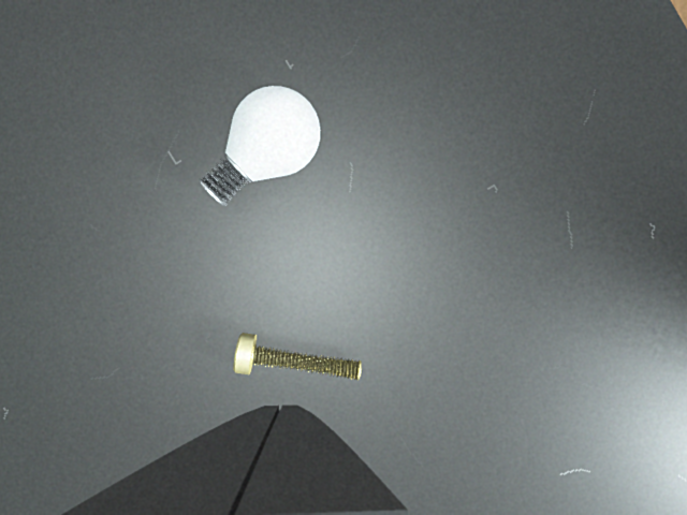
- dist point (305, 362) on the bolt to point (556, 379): 10.1 cm
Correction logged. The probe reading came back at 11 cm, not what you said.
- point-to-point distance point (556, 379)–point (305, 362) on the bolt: 11 cm
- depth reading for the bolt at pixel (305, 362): 23.4 cm
